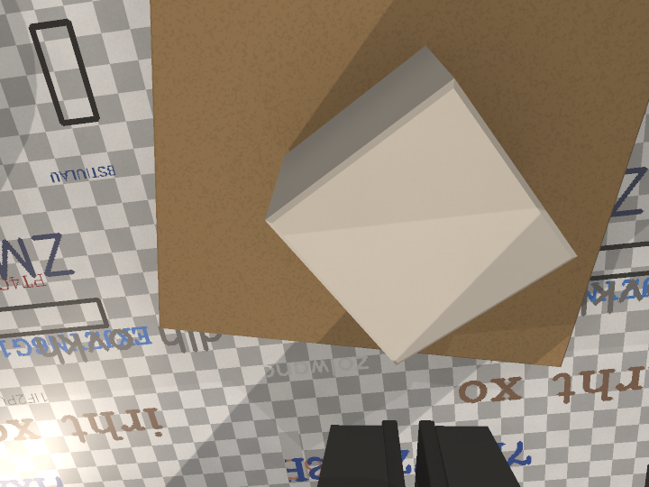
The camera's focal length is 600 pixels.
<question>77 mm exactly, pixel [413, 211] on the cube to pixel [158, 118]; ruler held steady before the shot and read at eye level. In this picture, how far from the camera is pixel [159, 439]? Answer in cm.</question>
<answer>22.8 cm.</answer>
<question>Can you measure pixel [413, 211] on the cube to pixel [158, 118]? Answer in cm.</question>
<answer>7.7 cm.</answer>
